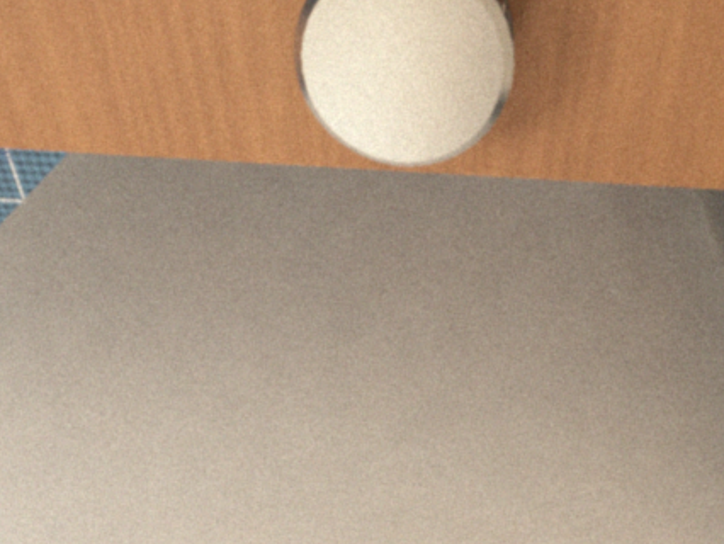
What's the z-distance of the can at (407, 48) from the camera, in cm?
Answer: 30.3
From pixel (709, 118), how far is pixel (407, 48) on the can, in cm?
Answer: 13.7
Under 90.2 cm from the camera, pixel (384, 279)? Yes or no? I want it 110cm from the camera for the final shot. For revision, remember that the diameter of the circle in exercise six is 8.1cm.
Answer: yes
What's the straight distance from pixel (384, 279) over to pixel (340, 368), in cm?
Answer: 12.8
